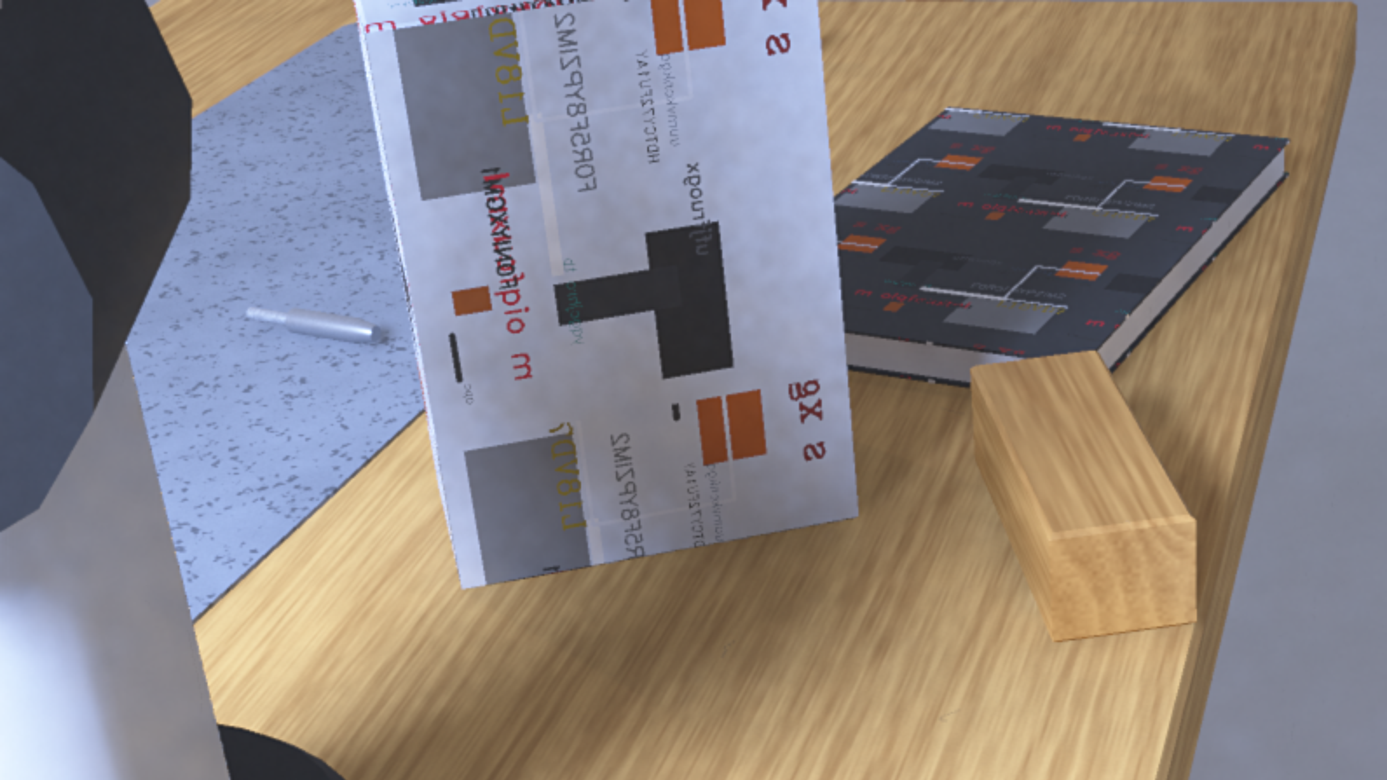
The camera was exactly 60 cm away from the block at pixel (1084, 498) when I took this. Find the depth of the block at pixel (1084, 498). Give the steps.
Depth: about 60.0 cm (your figure)
So the depth is 60.0 cm.
